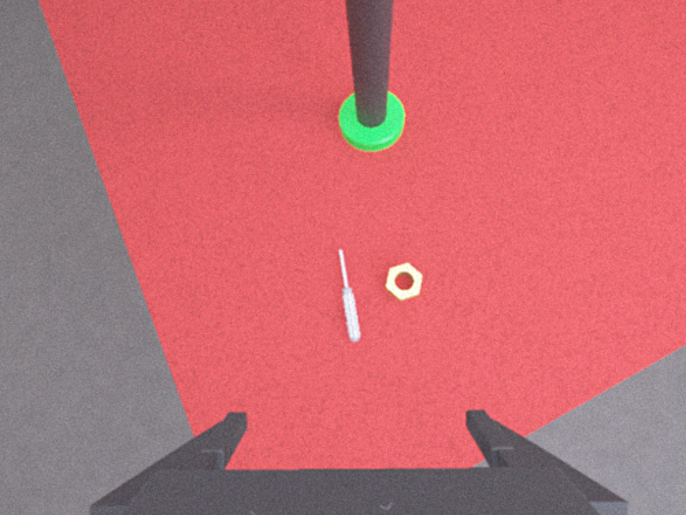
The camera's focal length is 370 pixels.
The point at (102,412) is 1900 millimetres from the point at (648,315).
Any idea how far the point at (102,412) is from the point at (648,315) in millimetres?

You said it's 1900 millimetres.

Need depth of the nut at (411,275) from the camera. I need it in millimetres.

517 millimetres.

